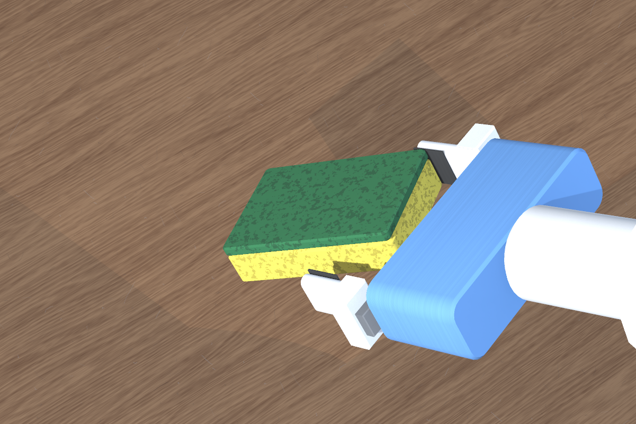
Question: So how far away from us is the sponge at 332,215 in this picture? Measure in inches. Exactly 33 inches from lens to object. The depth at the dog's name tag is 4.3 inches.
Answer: 33 inches

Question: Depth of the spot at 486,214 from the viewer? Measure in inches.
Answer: about 30.5 inches

